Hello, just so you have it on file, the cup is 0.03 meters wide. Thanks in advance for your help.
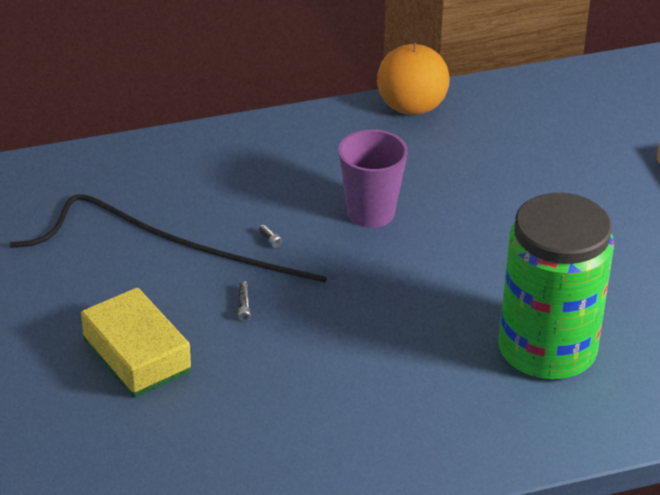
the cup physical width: 0.03 meters.
